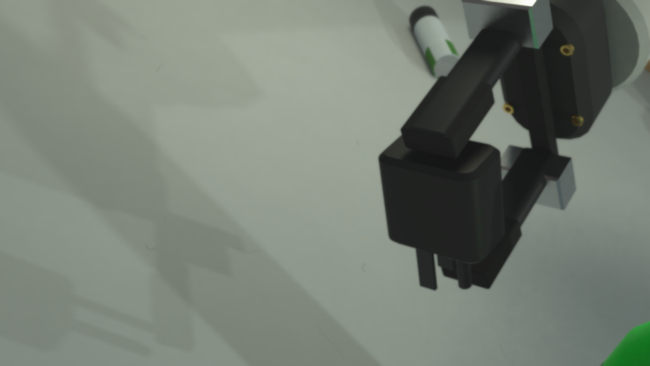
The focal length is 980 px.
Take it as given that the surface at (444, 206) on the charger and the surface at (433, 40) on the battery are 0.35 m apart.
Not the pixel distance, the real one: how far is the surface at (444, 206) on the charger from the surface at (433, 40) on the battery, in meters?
0.35 m.
